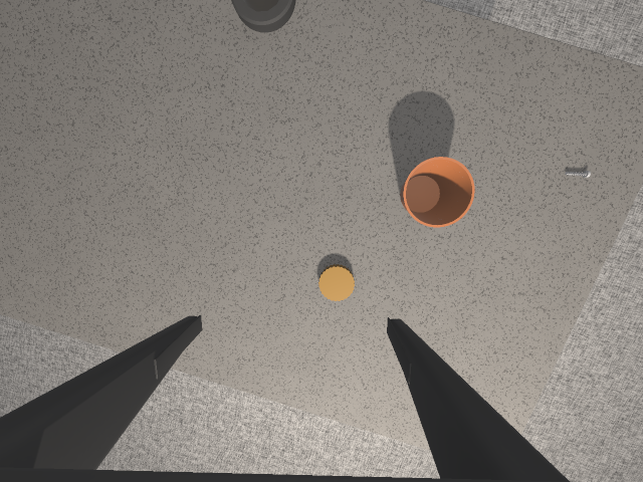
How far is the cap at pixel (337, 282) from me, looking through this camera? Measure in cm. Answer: 43 cm
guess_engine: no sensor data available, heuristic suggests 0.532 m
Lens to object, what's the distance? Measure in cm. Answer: 43 cm
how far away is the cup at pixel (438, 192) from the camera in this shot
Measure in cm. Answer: 41.4 cm
